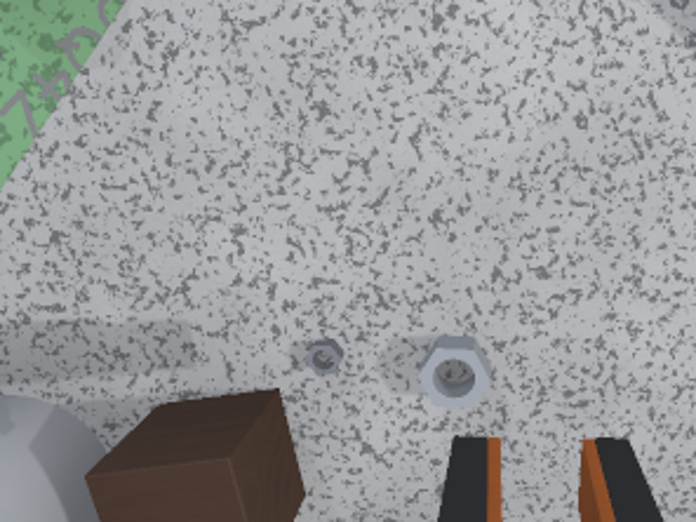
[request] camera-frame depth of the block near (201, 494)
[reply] 0.184 meters
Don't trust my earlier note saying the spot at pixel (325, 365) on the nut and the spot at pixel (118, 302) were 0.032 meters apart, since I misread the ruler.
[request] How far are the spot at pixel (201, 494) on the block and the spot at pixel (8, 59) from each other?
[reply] 0.133 meters
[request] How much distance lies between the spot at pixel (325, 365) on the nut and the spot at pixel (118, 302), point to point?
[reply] 0.067 meters
